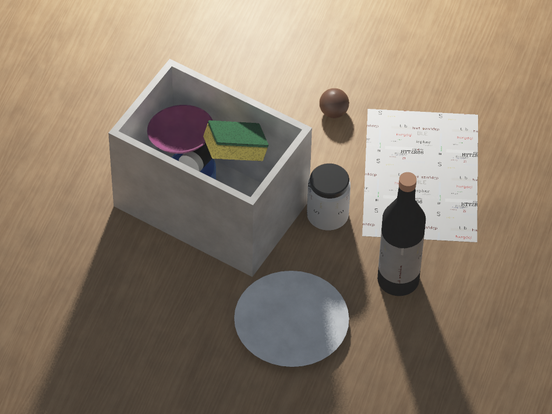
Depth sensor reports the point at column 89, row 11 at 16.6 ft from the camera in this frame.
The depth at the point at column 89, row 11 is 16.6 ft.
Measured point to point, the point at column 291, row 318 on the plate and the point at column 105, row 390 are 1.3 ft apart.
